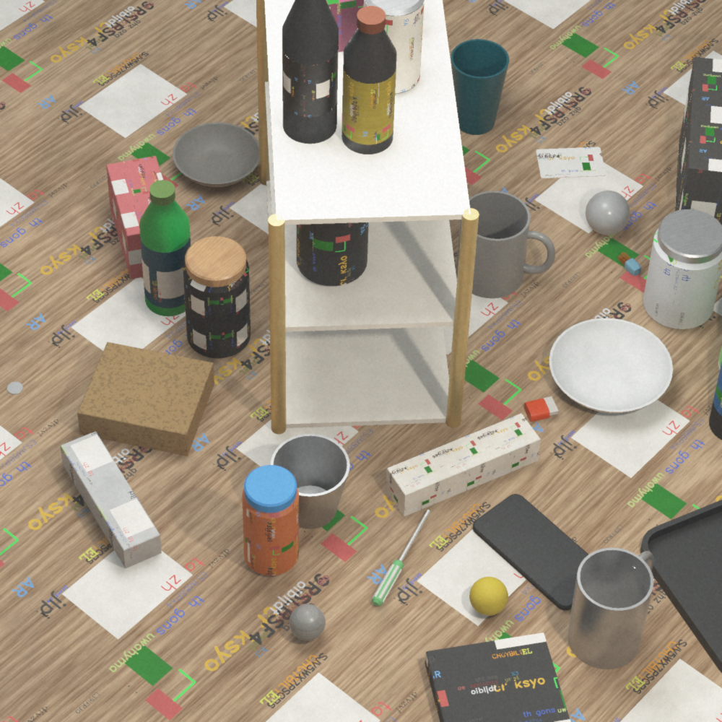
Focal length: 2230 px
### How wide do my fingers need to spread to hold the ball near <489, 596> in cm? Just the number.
4

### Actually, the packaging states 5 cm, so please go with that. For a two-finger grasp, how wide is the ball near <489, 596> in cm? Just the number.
5

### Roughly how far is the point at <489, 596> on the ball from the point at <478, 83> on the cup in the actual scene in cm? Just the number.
91

